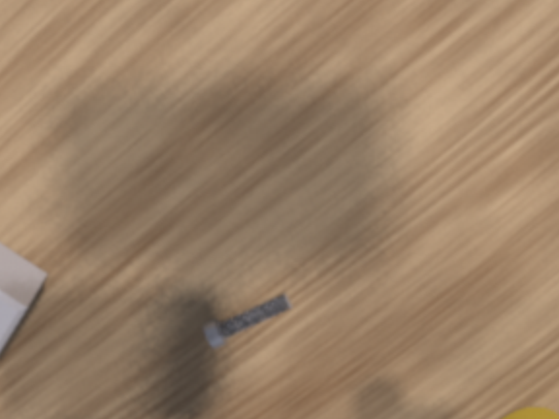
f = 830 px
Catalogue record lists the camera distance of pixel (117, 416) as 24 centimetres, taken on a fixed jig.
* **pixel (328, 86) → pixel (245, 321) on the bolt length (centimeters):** 7
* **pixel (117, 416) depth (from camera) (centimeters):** 24
